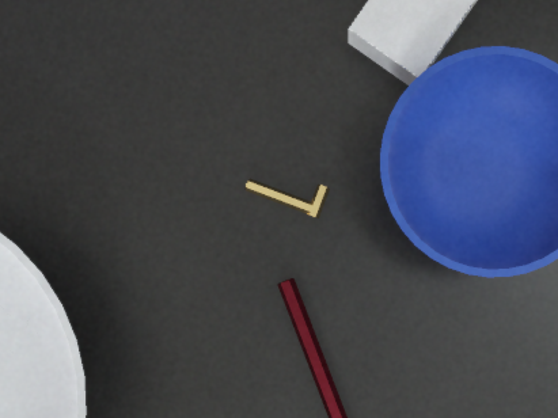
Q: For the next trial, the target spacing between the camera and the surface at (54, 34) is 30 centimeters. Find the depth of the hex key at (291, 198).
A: Approx. 24.1 centimeters
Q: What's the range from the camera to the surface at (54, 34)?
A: Approx. 26 centimeters
